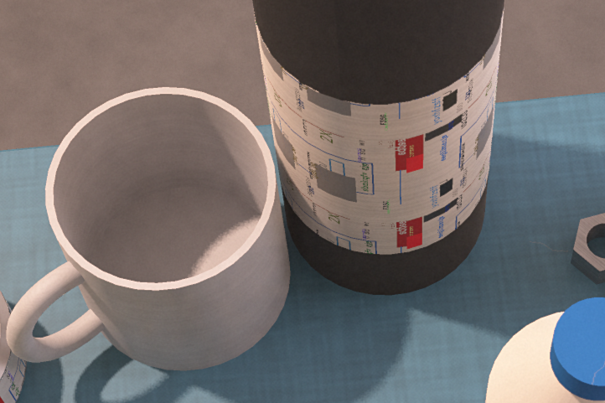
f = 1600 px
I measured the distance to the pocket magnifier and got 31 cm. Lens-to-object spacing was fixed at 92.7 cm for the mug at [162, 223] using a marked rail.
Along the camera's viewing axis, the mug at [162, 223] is 92.7 cm out.
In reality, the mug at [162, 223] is 12.3 cm wide.
